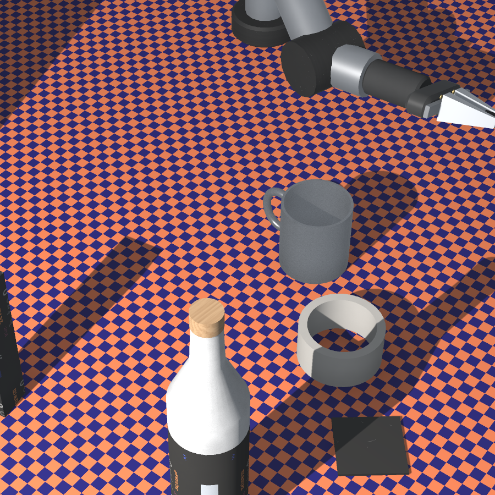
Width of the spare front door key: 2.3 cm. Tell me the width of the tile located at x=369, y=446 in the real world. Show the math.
Distance ≈ 128.8 cm
Endpoints: (334, 446), (404, 445)
Size in pixels = √((404 - 334)² + (446 - 445)²) = 70 px
Focal length ≈ 1230 px
Real size = distance · size in pixels / focal length = 128.8 · 70 / 1230 = 7.3 cm
